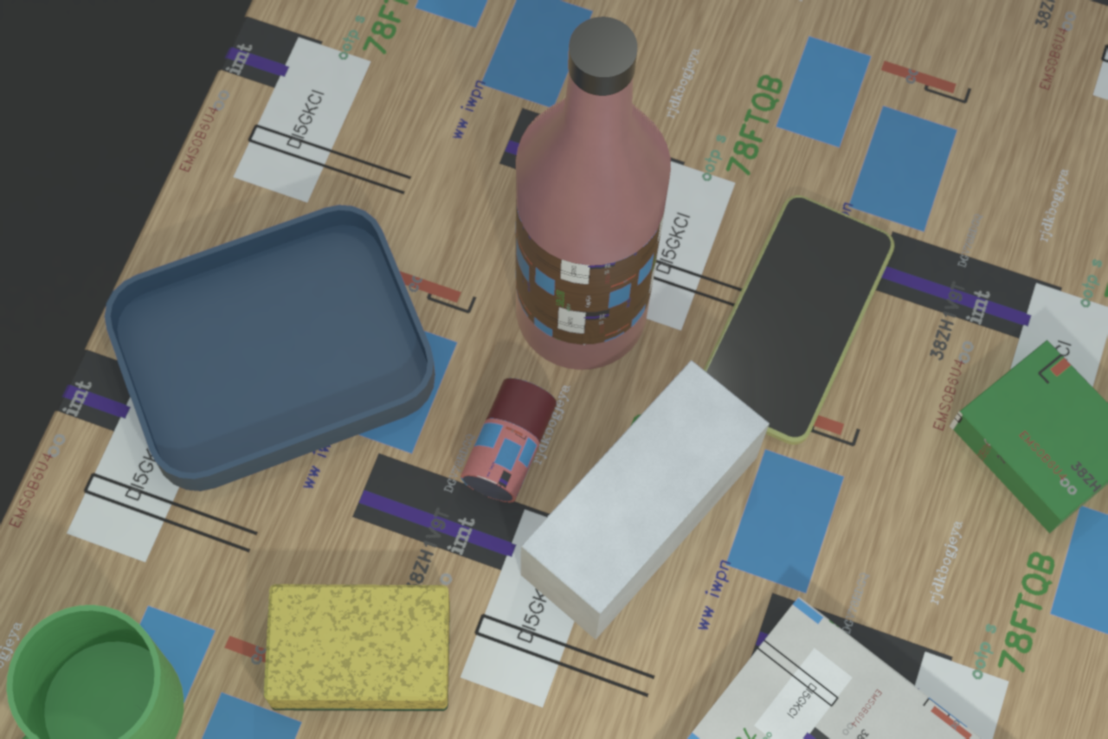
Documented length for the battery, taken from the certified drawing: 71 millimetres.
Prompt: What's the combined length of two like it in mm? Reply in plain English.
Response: Going by the figure you gave, it's 142 millimetres.

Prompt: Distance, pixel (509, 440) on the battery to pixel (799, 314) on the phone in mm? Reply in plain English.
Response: A straight line from pixel (509, 440) on the battery to pixel (799, 314) on the phone would be 200 millimetres long.

